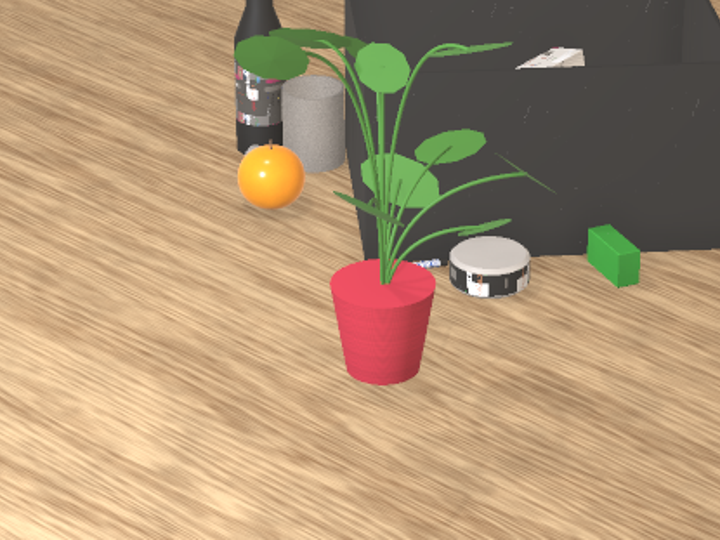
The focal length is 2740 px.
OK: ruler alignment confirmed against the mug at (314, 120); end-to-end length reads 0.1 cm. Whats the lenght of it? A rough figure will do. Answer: It looks closer to 0.1 m, so I'd double-check that 0.1 cm.
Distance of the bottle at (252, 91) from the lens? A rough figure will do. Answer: 3.2 m
